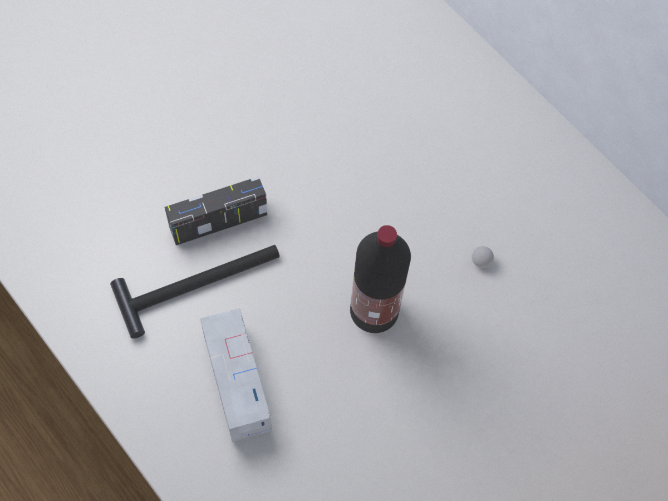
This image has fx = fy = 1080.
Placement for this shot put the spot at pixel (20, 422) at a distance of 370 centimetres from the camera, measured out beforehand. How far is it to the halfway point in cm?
185 centimetres.
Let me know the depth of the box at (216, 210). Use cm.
263 centimetres.
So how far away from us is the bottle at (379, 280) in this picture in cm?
234 centimetres.
